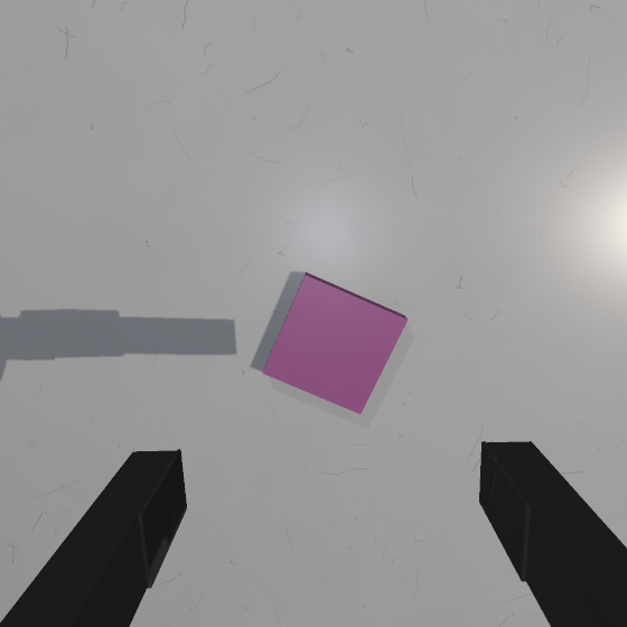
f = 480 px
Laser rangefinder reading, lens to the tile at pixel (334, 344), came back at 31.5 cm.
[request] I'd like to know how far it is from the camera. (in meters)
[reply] 0.315 m
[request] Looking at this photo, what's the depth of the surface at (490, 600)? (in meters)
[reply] Approx. 0.372 m
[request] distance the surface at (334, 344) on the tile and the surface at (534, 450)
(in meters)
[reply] Approx. 0.171 m
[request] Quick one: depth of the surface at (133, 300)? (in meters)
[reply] Approx. 0.325 m
